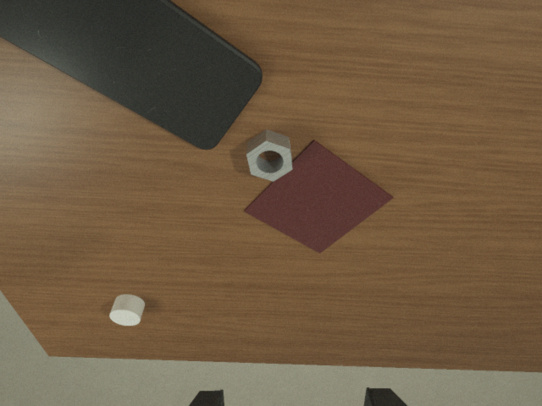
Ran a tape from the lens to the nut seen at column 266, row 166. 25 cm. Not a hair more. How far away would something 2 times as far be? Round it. 50 cm
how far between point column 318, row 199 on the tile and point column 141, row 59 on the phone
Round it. 15 cm
